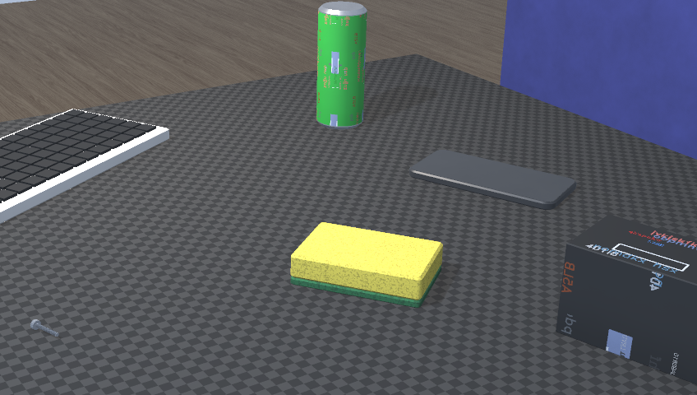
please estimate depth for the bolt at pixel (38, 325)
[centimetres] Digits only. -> 73.7
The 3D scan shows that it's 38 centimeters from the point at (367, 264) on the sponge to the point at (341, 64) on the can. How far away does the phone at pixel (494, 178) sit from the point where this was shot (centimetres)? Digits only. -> 100
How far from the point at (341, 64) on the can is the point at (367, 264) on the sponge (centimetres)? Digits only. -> 38
